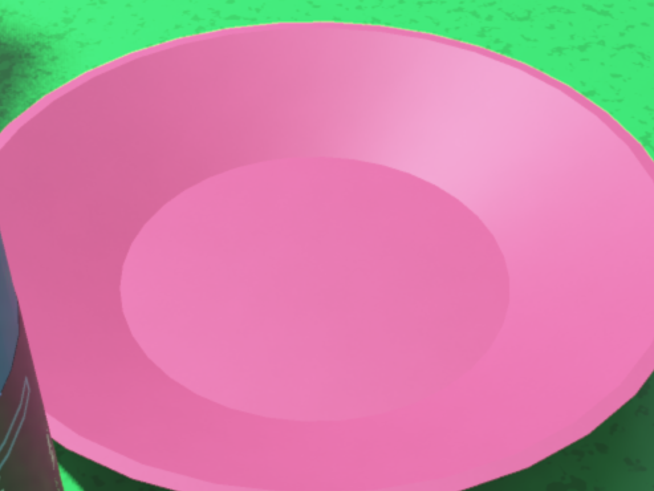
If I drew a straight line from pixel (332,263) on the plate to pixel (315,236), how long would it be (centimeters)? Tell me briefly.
That's roughly 0.9 cm.
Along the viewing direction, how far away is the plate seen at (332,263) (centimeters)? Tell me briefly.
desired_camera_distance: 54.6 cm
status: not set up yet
I'd estimate 23.7 cm.
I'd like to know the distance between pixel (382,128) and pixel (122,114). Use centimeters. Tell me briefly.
Around 6.1 cm, point to point.
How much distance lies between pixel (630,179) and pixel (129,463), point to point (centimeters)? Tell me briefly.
Just about 12.1 cm.
